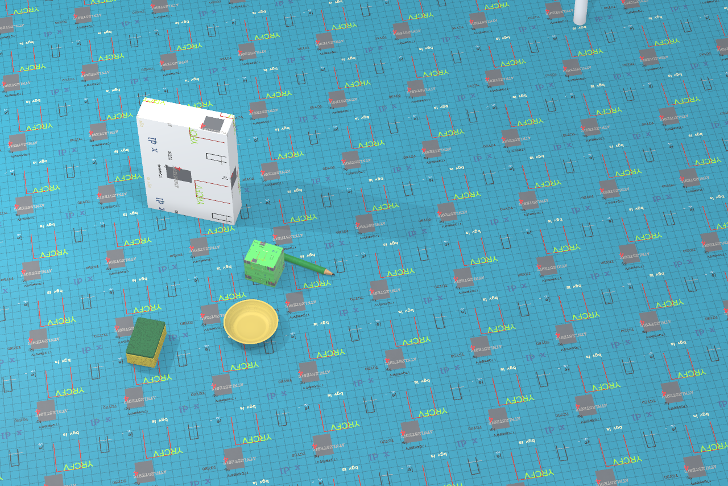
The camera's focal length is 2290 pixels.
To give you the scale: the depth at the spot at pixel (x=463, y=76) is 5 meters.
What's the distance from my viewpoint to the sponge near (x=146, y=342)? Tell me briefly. Along the camera's viewing axis, the sponge near (x=146, y=342) is 4.53 meters out.
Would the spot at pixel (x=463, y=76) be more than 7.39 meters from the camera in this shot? No.
